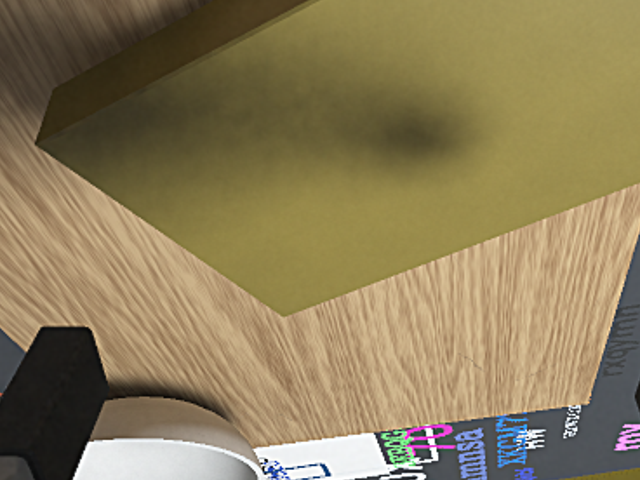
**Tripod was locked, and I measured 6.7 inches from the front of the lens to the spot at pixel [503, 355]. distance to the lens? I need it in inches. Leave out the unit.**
6.7

